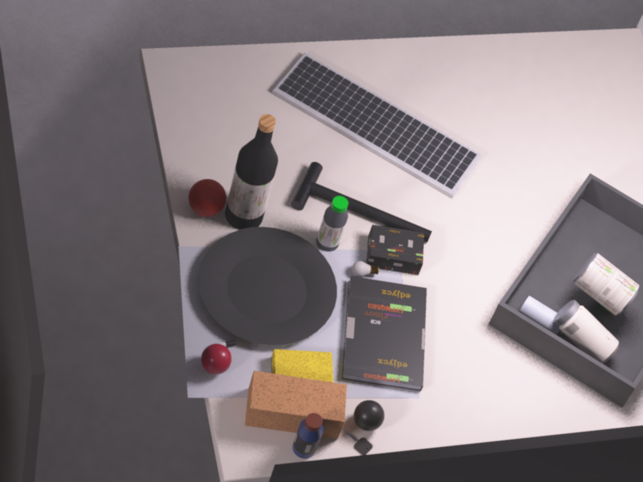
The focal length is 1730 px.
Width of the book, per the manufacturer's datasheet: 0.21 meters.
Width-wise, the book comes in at 0.21 meters.
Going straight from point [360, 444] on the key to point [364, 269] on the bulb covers 0.5 meters.
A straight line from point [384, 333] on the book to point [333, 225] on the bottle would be 0.32 meters long.
